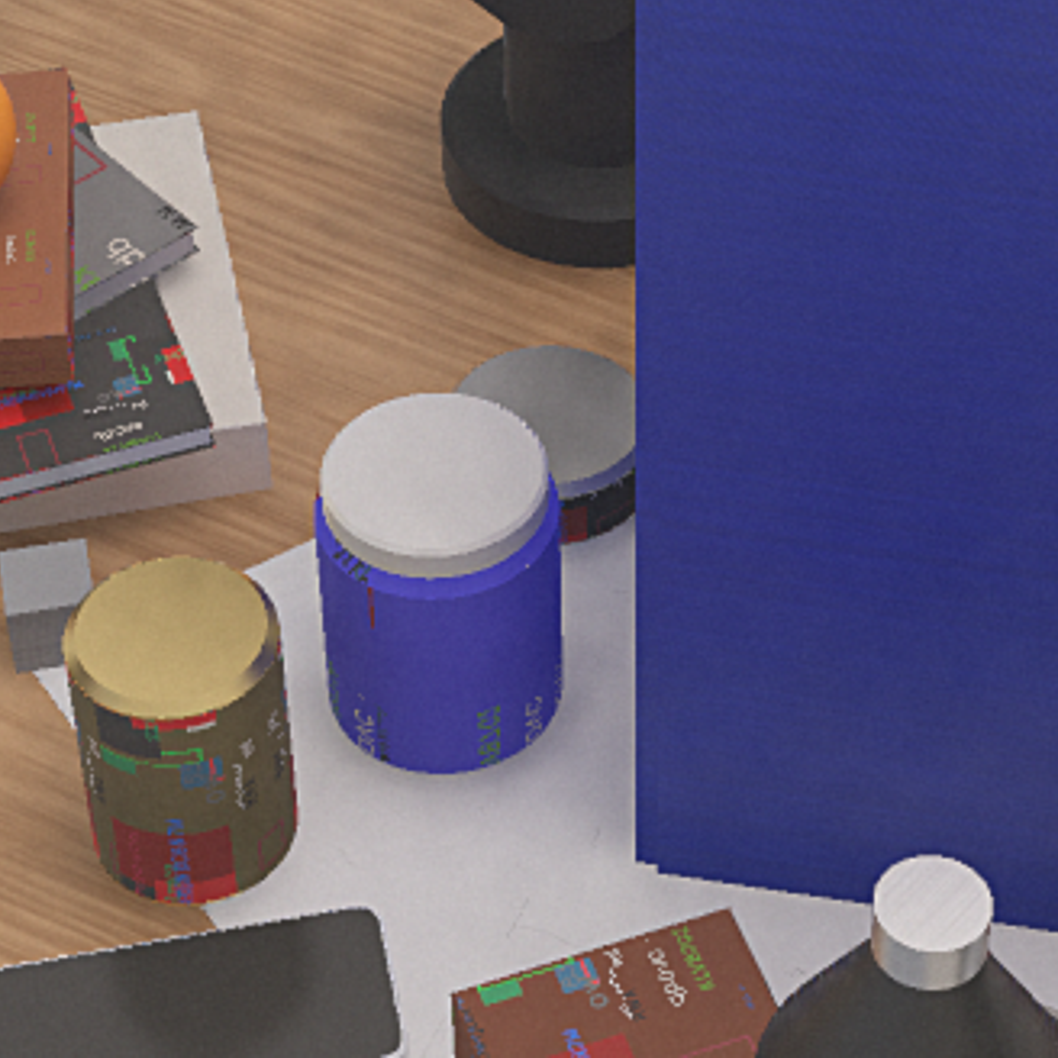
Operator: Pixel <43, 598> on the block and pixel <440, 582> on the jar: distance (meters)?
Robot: Roughly 0.18 meters in a straight line.
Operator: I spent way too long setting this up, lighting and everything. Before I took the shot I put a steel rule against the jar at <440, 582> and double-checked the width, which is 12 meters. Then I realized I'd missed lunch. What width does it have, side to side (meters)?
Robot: That 12 meters doesn't fit this picture. I'd estimate 0.08 meters.
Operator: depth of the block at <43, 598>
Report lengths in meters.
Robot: Depth: 1.36 meters.
